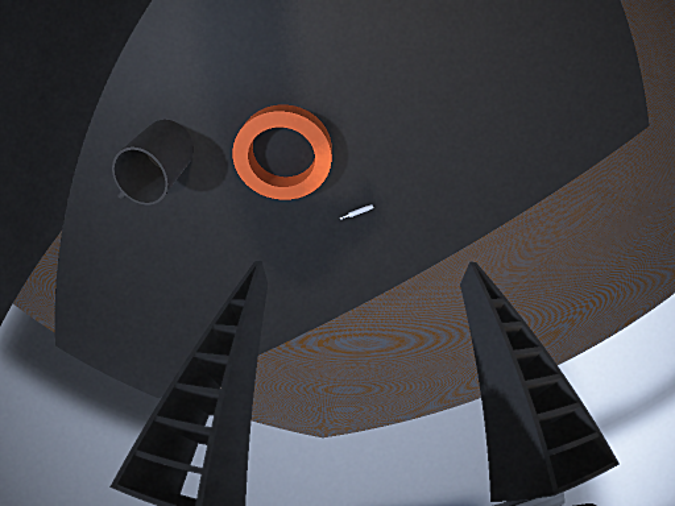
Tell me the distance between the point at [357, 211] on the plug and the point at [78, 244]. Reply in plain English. About 53.4 cm apart.
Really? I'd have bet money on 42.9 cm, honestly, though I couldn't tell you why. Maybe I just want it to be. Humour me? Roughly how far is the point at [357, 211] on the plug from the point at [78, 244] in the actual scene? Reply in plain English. They're about 53.4 cm apart.
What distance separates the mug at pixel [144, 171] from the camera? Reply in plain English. 31.8 cm, roughly.
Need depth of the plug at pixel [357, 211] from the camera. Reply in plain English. Looks like 39.6 cm.
